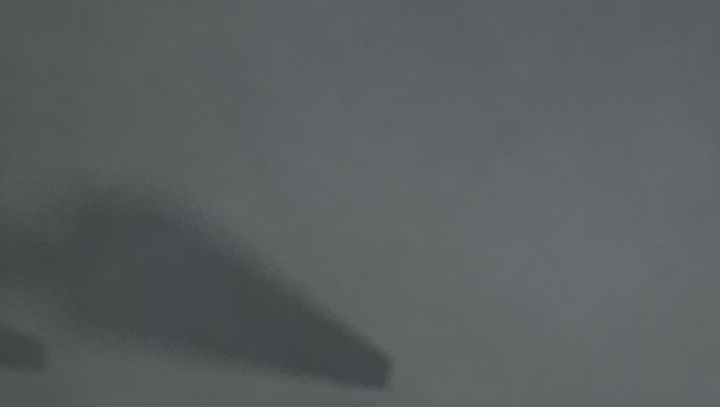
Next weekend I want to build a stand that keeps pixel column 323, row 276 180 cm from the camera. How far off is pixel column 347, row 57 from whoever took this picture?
I'd say 13.6 cm.
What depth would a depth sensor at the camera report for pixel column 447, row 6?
It's about 13.5 cm away.
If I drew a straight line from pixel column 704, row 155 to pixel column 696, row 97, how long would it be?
Somewhere around 1.3 cm.
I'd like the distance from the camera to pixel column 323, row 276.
Somewhere near 14.5 cm.
